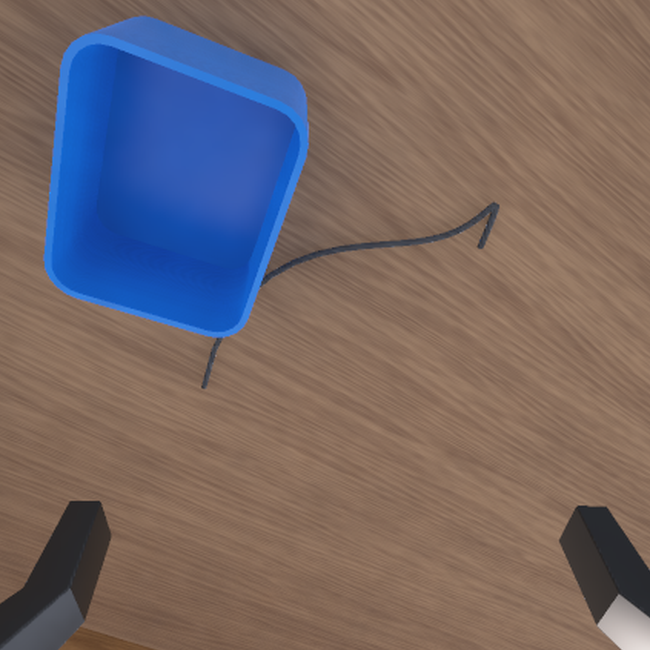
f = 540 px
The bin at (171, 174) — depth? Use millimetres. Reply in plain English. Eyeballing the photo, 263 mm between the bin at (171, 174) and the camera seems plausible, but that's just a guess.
Its depth is about 320 mm.
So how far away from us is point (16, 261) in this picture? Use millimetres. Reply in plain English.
349 mm or so.
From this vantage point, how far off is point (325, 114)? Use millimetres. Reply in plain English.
The camera is 309 mm from point (325, 114).
